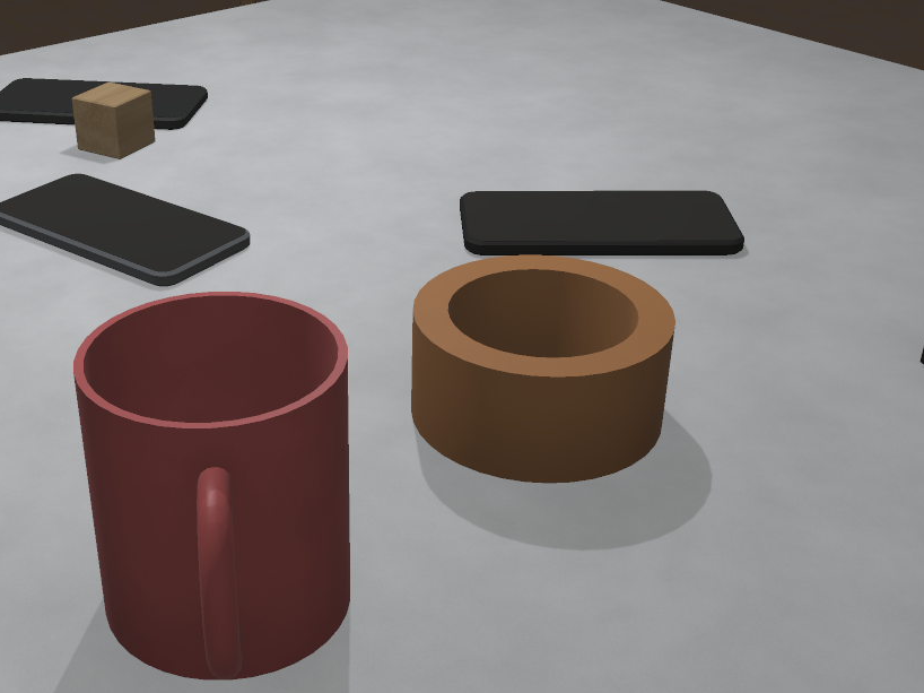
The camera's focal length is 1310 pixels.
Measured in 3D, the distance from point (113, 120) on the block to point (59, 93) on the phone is 120 mm.
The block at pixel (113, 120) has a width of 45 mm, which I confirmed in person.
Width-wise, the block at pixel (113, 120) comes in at 45 mm.
